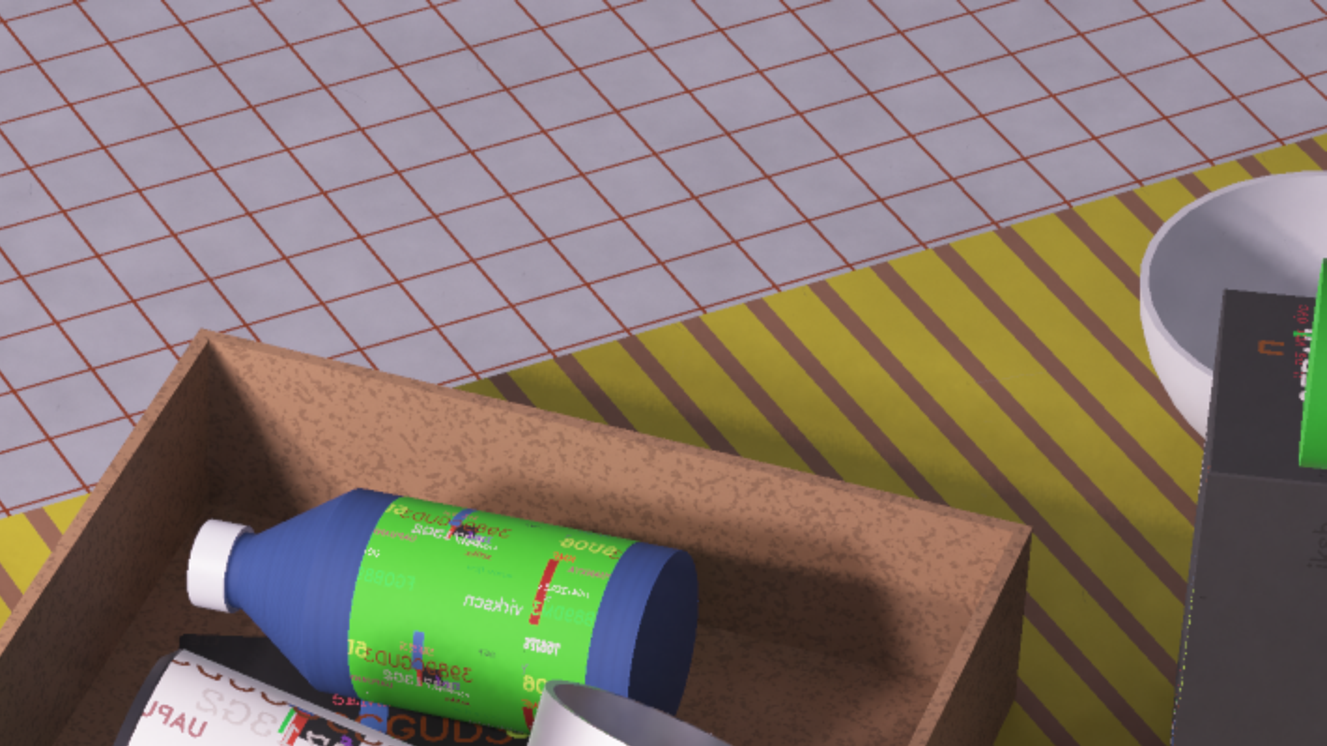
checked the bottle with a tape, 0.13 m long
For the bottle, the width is 0.05 m.
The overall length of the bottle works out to 0.13 m.
